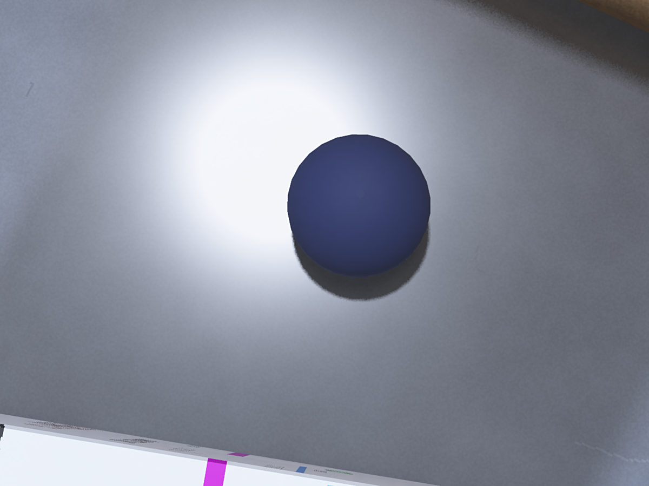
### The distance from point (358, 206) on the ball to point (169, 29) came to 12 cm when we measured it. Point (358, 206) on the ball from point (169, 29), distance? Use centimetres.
12 cm

